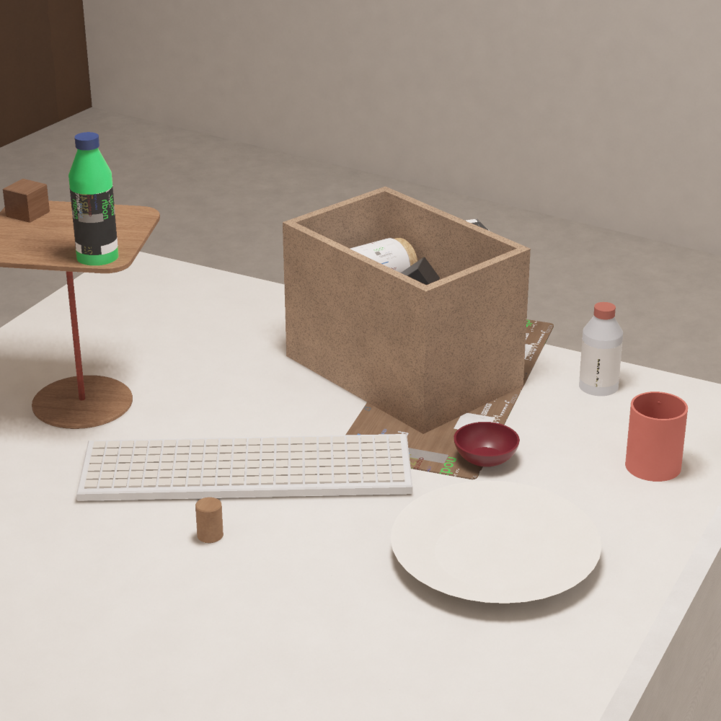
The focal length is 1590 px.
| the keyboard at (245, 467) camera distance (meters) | 2.1 |
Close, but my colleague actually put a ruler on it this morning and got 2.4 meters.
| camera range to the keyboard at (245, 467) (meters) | 2.4 |
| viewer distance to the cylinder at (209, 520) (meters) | 2.2 |
